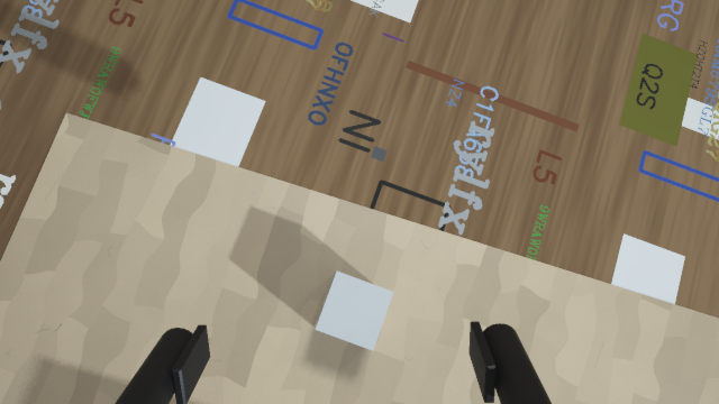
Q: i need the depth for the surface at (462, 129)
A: Around 0.235 m.
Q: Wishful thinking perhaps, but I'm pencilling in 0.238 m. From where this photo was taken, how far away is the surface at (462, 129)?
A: Around 0.235 m.
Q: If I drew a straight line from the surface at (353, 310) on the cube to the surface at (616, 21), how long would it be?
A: Around 0.185 m.
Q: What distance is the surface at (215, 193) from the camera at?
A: Around 0.219 m.
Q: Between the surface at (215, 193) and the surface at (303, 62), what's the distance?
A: Around 0.069 m.
